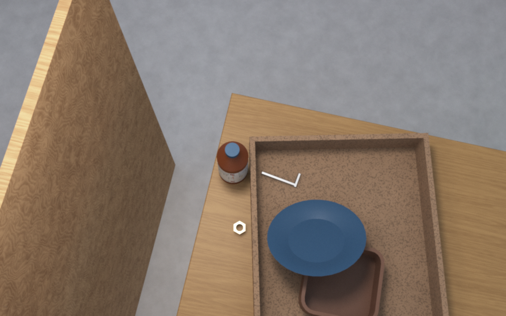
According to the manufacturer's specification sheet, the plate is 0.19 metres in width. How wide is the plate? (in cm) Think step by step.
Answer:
True size ≈ 19.0 cm (your figure)
So the width is 19.0 cm.
